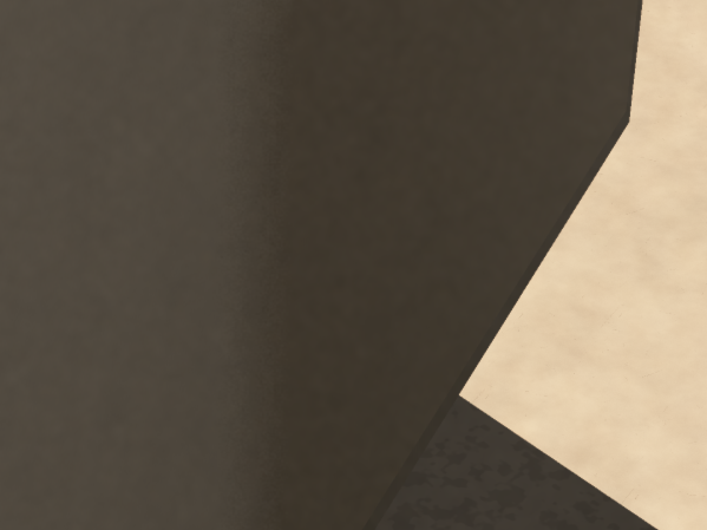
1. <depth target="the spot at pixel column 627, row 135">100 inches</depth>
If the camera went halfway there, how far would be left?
50 inches.
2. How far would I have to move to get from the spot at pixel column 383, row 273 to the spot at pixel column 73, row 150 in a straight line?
9.6 inches.
